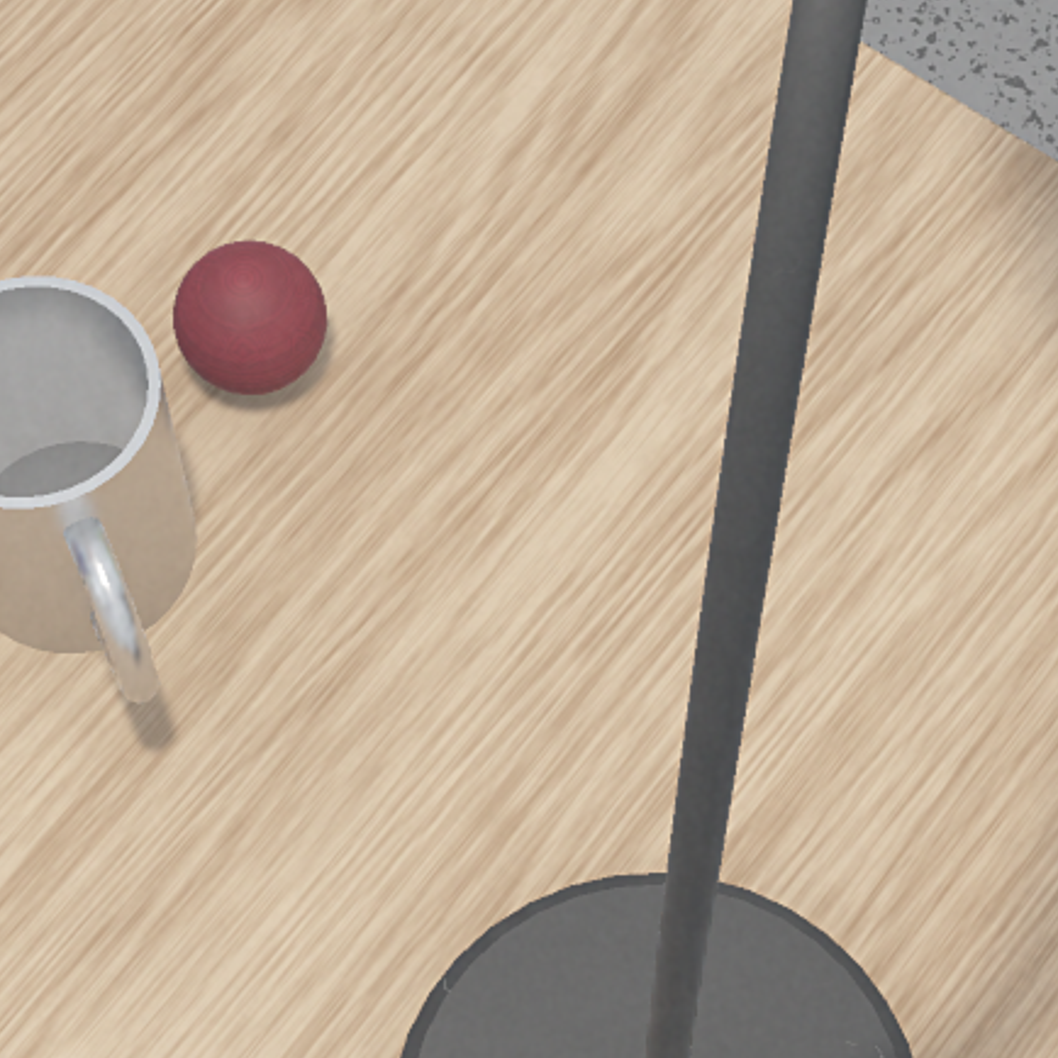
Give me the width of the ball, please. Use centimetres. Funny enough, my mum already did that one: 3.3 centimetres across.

3.3 cm wide.

